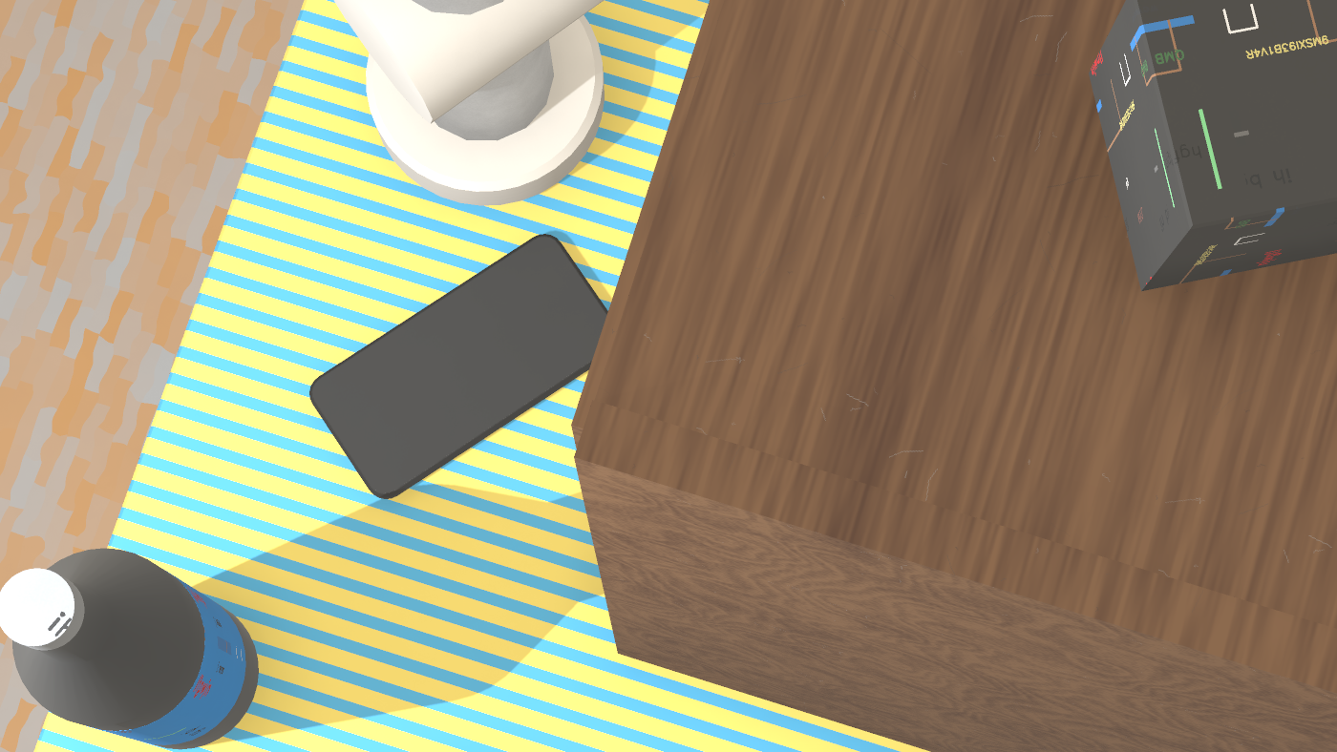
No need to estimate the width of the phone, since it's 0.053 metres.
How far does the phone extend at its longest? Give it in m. 0.109 metres end to end.
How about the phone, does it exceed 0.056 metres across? no
